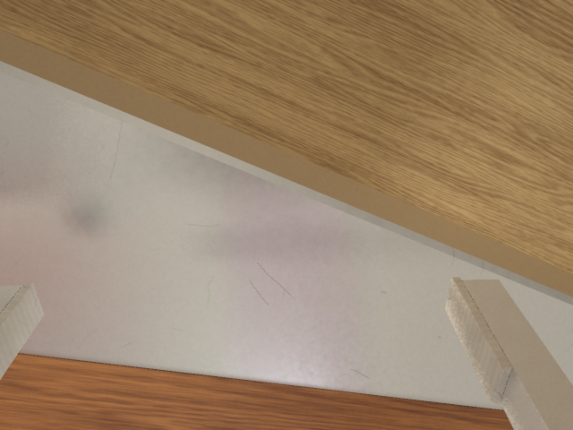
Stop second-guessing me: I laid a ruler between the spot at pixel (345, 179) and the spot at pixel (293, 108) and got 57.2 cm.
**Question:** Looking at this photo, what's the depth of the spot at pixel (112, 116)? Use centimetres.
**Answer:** 9.9

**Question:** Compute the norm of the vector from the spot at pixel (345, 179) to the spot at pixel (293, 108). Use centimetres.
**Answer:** 57.2

